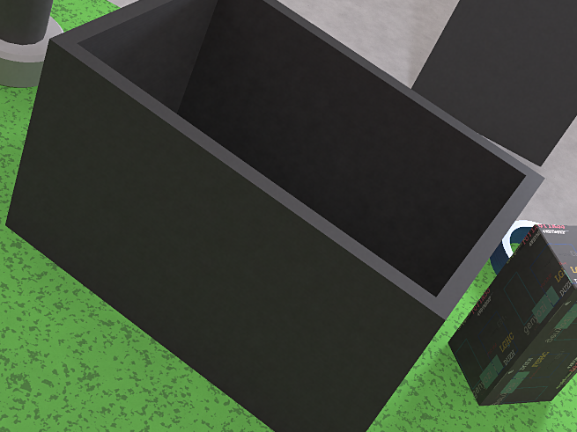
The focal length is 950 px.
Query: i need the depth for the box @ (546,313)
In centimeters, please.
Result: Around 68 centimeters.
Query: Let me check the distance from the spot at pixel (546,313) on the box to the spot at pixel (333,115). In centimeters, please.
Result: Around 22.2 centimeters.
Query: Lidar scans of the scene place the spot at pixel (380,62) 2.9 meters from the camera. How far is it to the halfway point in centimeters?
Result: 145 centimeters.
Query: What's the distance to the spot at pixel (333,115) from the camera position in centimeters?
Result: Around 72 centimeters.
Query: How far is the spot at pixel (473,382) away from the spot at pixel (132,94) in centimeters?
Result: Around 34.5 centimeters.
